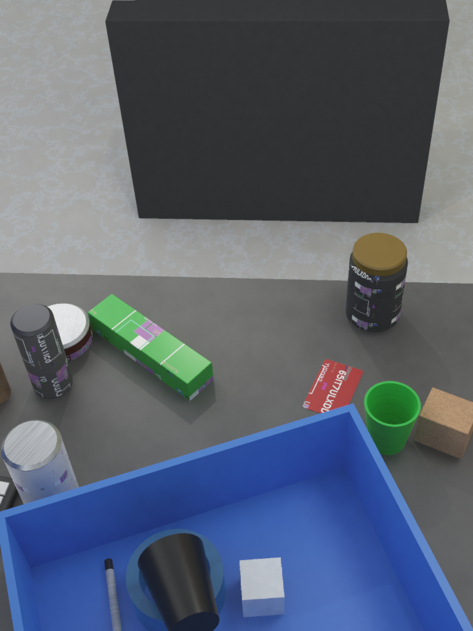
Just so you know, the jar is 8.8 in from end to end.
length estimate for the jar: 8.8 in.
